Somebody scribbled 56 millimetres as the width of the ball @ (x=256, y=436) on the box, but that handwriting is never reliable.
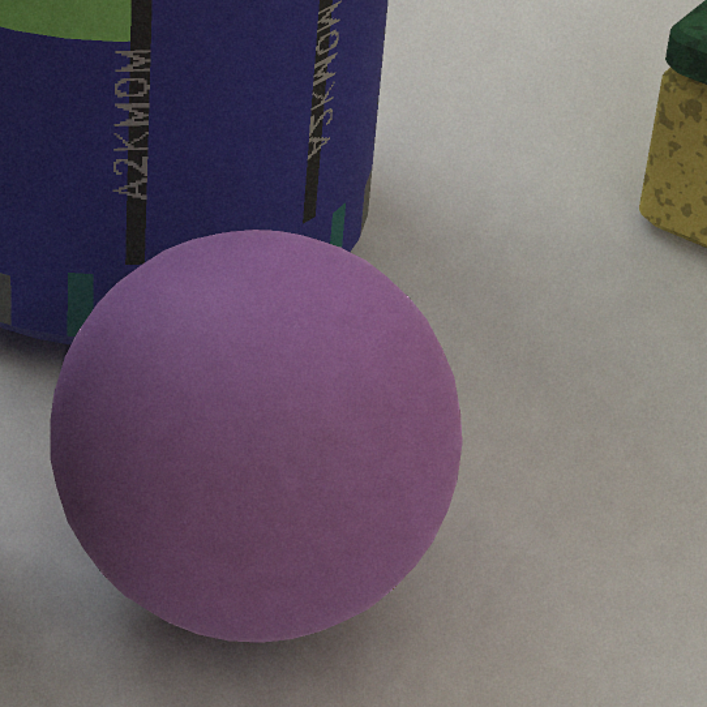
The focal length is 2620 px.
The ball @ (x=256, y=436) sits 267 millimetres from the camera.
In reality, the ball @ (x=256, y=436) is 44 millimetres wide.
